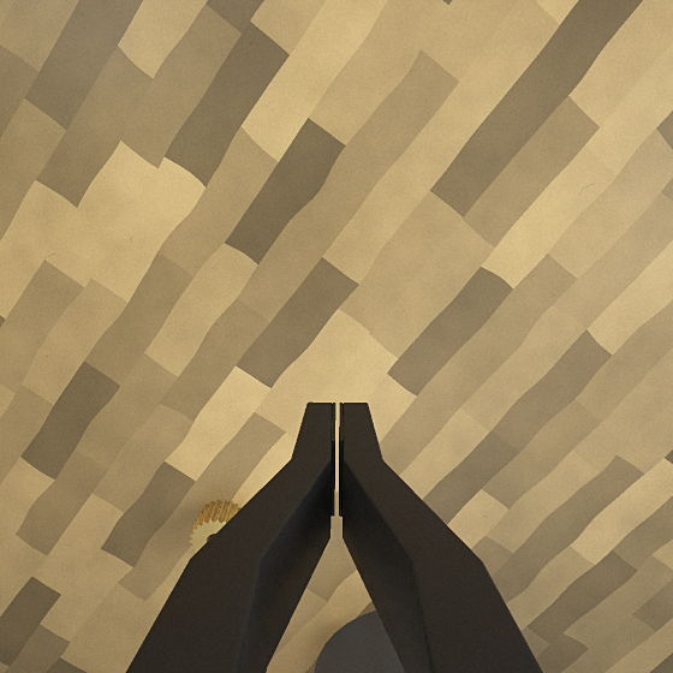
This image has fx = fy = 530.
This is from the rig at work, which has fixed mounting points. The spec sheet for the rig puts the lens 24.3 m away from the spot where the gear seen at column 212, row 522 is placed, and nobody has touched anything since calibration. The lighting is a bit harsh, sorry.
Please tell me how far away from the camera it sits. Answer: That 24.3 m doesn't fit this picture. I'd estimate 24.3 cm.
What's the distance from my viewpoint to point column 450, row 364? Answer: 23.7 cm
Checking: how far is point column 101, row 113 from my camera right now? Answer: 20.8 cm
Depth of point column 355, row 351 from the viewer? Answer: 23.6 cm
